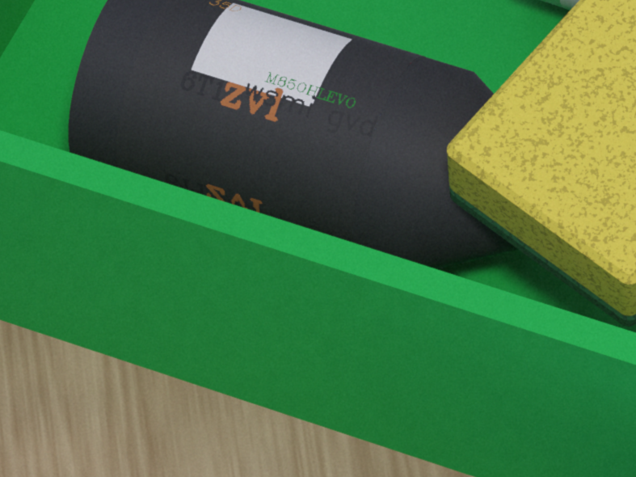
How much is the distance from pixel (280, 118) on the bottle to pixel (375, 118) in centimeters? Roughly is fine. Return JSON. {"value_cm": 3}
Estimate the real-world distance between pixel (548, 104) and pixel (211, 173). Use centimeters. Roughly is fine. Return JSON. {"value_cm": 10}
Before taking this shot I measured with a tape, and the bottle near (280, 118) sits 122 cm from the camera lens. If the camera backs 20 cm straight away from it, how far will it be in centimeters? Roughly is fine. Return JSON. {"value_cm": 142}
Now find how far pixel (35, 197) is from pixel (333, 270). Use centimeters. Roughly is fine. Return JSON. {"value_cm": 9}
